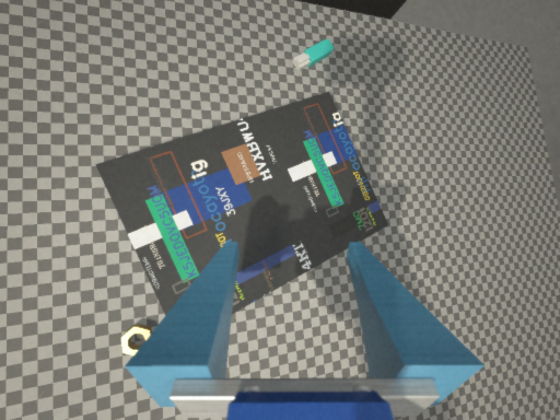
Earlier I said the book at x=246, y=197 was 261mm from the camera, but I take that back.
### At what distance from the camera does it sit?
About 221mm

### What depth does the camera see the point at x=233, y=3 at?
About 271mm

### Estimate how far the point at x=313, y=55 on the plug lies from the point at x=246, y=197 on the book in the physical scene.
About 175mm

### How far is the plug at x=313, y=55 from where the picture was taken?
About 278mm

